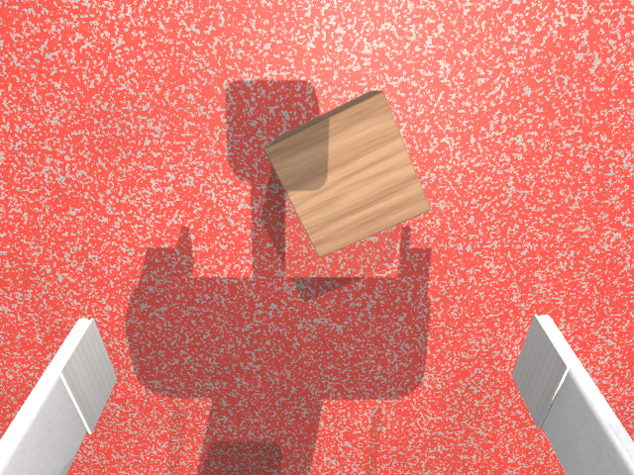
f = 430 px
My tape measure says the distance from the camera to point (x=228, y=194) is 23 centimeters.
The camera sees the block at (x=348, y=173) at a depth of 17 centimeters.
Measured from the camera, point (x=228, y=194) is 23 centimeters away.
